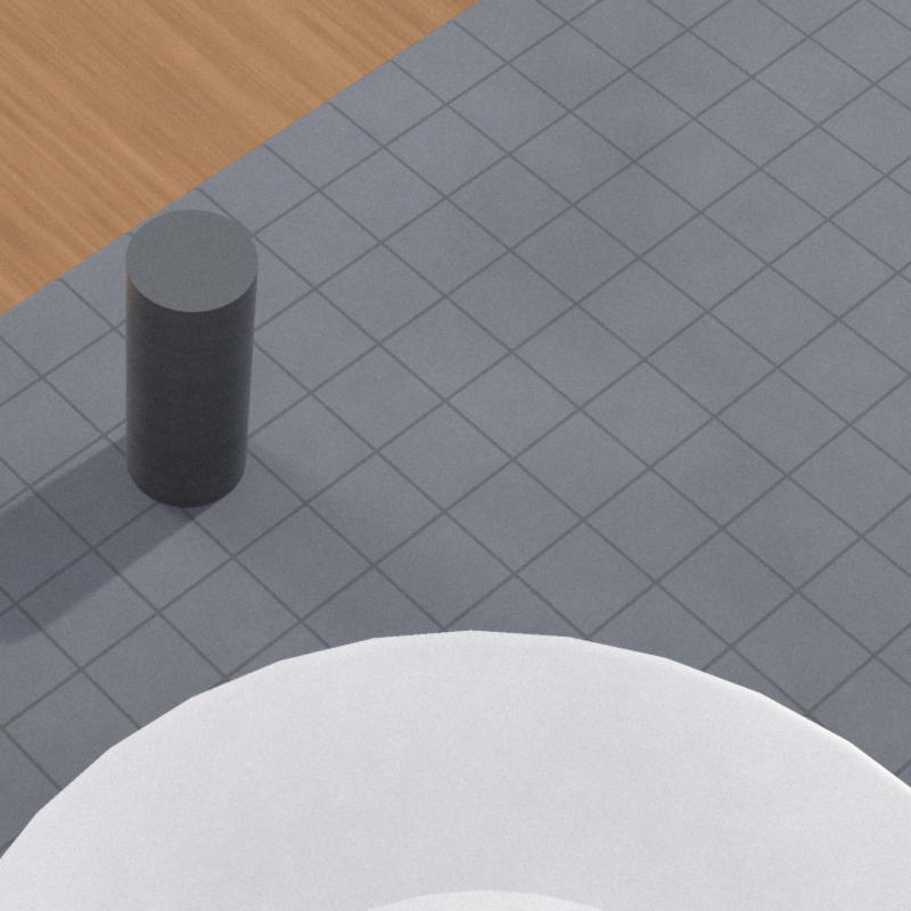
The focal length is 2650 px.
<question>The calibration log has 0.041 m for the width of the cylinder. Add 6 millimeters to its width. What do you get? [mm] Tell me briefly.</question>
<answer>Going by the figure you gave, it's 47 millimeters.</answer>
